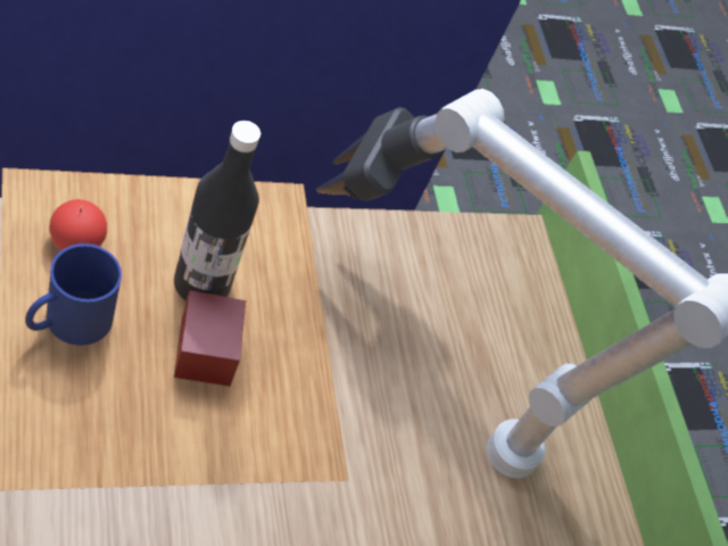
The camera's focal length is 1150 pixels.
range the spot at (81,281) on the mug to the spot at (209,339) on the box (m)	0.19
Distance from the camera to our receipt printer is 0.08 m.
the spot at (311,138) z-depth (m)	2.07
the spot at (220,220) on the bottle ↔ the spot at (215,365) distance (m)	0.18
